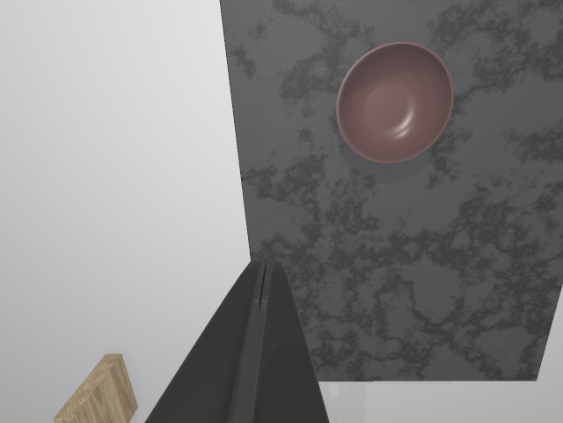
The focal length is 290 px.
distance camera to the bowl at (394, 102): 16.1 inches
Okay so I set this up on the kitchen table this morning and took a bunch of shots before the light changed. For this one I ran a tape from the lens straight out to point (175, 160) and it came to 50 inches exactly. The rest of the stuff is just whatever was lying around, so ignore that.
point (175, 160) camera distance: 50 inches
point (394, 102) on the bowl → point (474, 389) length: 72.8 inches
